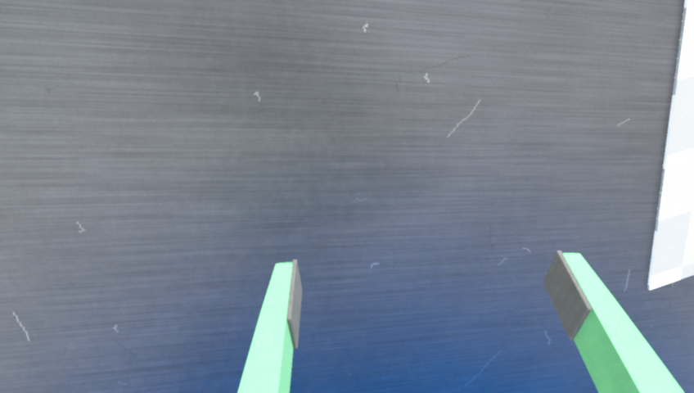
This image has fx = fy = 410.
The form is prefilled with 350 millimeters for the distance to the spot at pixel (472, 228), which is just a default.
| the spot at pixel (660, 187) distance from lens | 172 millimeters |
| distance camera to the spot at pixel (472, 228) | 161 millimeters |
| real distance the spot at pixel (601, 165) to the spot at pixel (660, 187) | 34 millimeters |
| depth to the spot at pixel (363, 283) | 161 millimeters |
